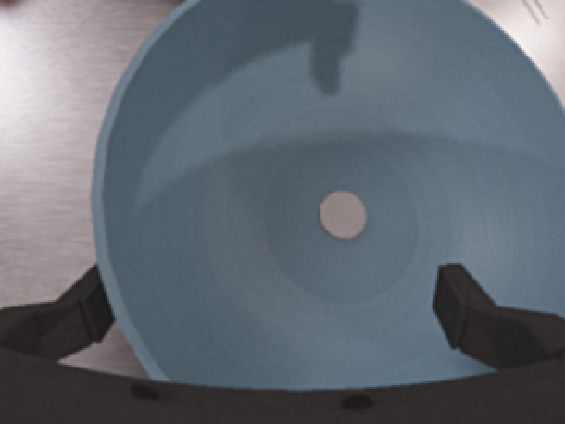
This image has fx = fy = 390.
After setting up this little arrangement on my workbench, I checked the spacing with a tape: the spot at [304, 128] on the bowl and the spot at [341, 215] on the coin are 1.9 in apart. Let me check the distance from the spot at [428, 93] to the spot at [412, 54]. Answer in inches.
About 0.9 in
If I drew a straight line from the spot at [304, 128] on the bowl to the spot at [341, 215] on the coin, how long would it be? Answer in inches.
1.9 in
